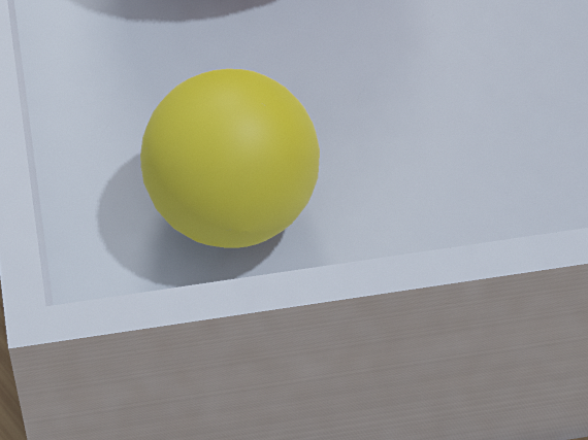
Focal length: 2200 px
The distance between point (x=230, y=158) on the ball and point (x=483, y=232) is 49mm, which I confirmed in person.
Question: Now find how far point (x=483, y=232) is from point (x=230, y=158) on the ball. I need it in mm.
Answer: 49mm

